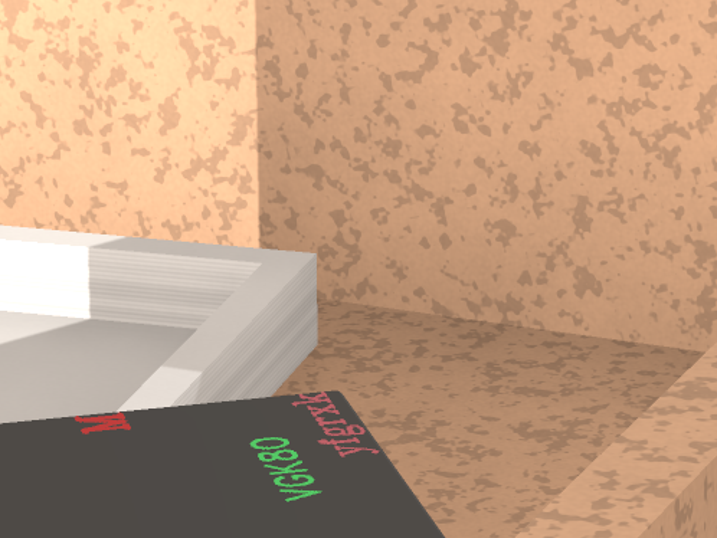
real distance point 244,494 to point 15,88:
172 millimetres
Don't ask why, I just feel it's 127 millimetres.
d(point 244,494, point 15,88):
172 millimetres
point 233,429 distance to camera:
495 millimetres
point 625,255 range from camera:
601 millimetres
